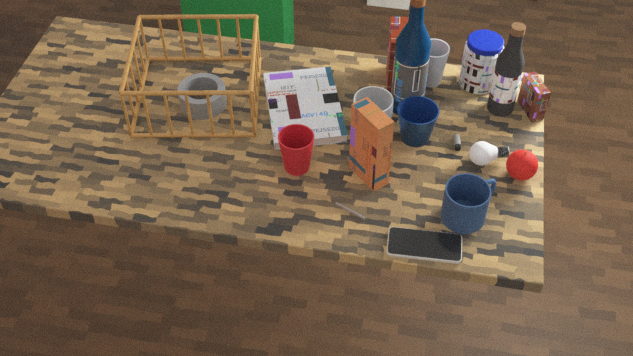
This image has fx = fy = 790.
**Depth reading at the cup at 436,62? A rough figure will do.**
Roughly 1.8 m.

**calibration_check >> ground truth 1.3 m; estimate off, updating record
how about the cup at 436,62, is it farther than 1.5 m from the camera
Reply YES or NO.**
NO.

